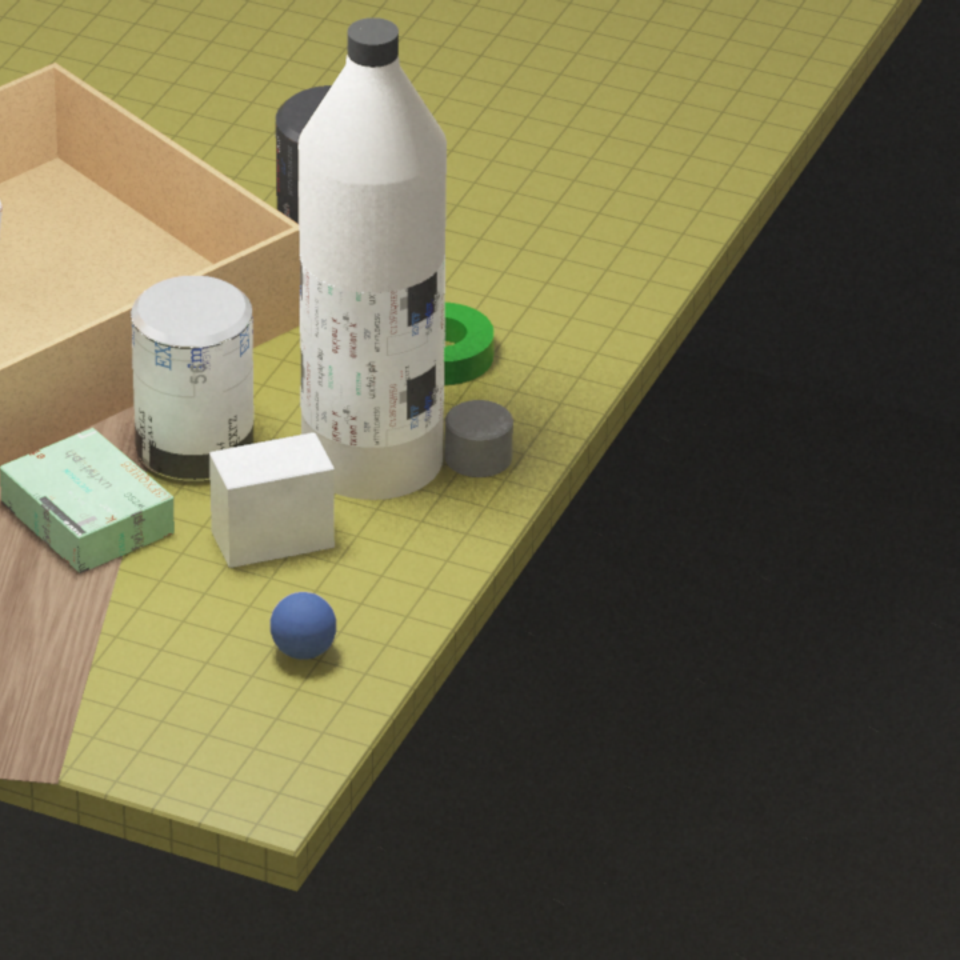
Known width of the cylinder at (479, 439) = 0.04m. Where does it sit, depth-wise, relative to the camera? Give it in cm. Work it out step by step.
Real span = 4.0 cm, as given
Edge pixels: (446, 438), (512, 438)
Span in the image = 512 - 446 = 66 px
Focal length: about 5090 px
Distance = focal length * real span / span in the image = 5090 * 4.0 / 66 = 308.5 cm
